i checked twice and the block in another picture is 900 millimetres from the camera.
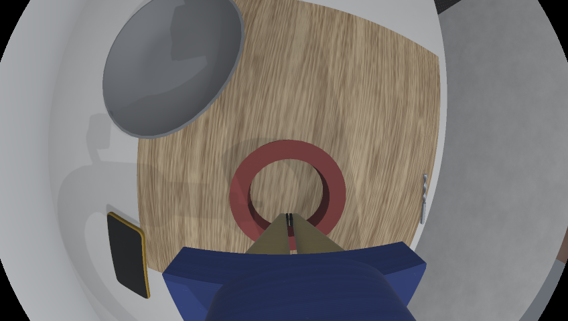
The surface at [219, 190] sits 185 millimetres from the camera.
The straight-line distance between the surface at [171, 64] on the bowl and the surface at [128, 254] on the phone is 262 millimetres.
